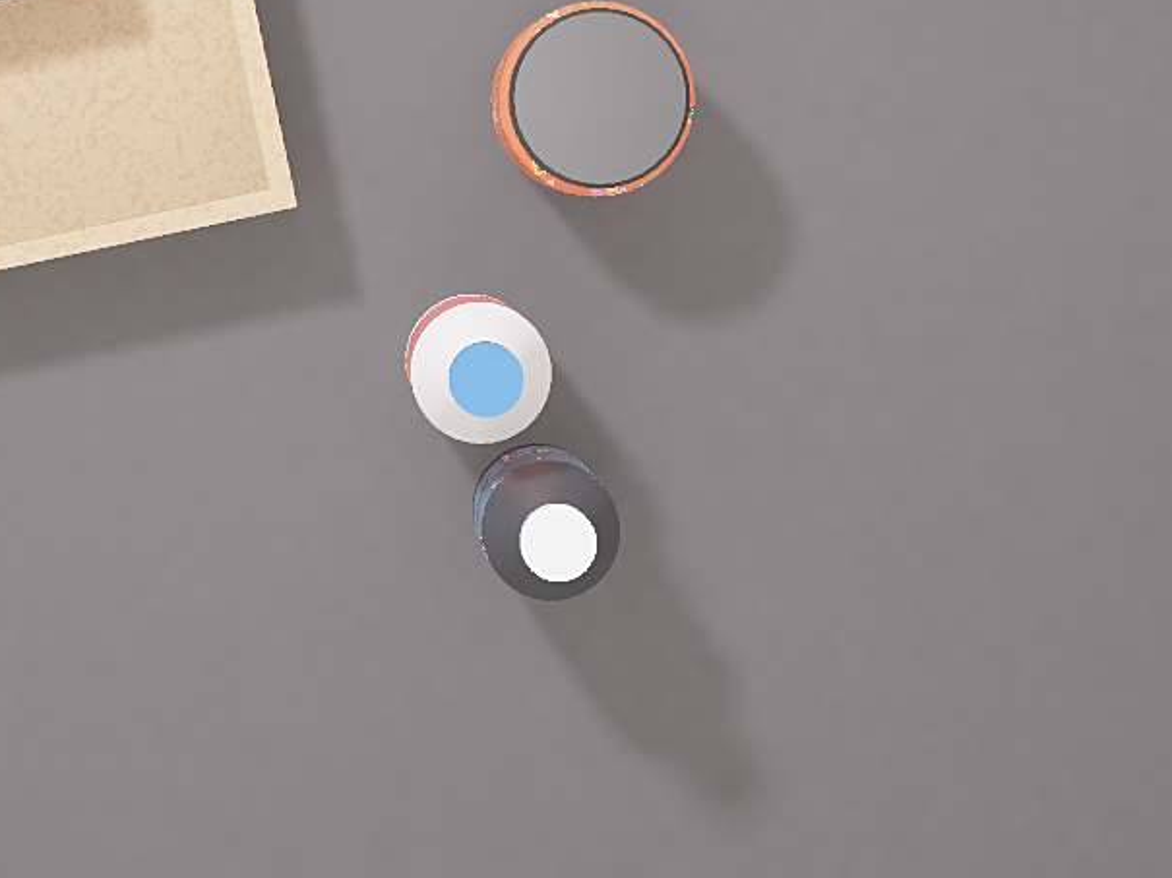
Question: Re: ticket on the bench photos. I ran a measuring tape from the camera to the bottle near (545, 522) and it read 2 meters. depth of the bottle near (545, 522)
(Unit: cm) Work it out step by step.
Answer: Depth ≈ 200.0 cm, as given
So the depth is 200.0 cm.
